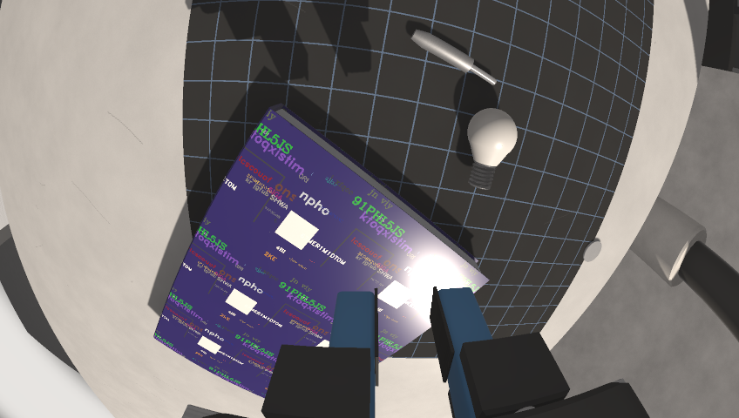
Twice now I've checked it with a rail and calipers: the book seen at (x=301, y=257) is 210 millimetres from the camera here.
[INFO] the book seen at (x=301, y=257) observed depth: 210 millimetres
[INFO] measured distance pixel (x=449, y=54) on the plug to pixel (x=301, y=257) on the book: 177 millimetres
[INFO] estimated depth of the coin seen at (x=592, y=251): 256 millimetres
